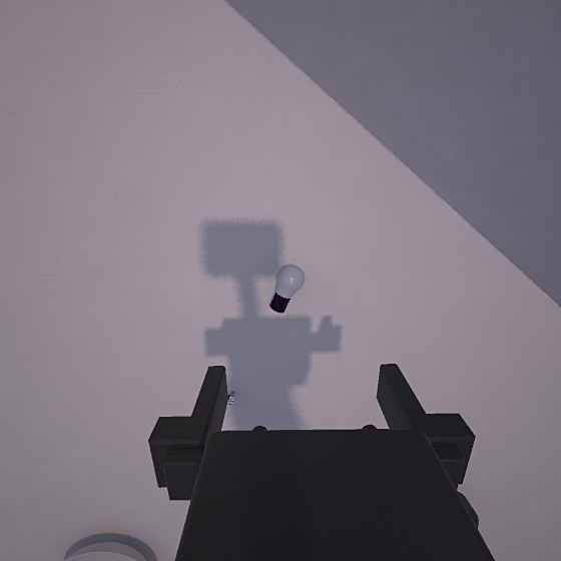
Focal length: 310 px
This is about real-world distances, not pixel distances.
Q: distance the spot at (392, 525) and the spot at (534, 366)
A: 34 cm.
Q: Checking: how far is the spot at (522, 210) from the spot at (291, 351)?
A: 132.5 cm.
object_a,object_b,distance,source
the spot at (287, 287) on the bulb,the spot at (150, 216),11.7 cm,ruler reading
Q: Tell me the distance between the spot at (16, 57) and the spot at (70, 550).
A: 47.2 cm.
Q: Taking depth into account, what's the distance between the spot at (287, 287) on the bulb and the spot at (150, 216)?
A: 11.7 cm.
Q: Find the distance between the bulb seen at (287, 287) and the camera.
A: 23.9 cm.
